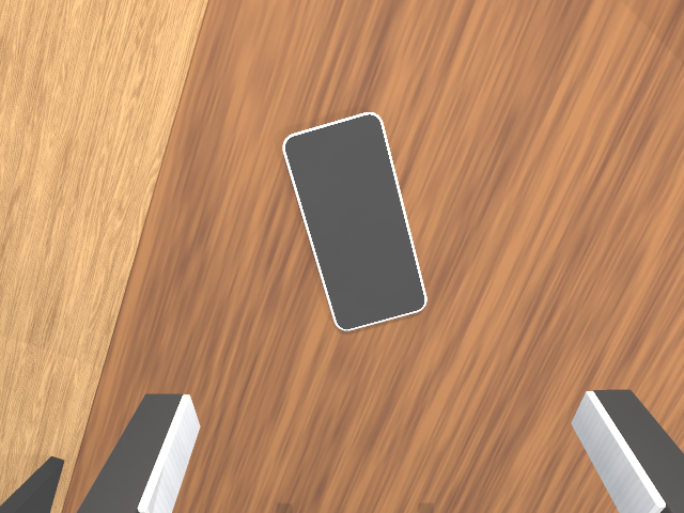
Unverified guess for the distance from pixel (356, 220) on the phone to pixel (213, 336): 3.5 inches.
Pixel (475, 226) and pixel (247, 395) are 9.4 inches apart.
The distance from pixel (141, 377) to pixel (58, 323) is 48.3 inches.
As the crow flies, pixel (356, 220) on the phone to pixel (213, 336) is 6 inches.
